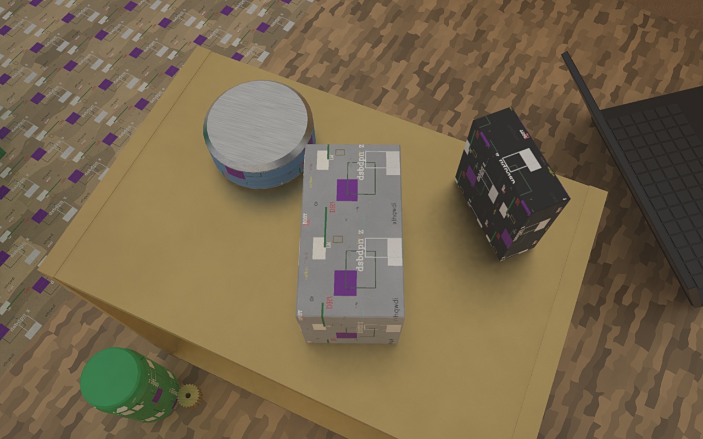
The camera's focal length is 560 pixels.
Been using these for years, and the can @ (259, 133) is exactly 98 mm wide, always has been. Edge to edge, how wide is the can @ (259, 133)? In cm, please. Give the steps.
Actual size ≈ 9.8 cm (from the question)
So the width is 9.8 cm.
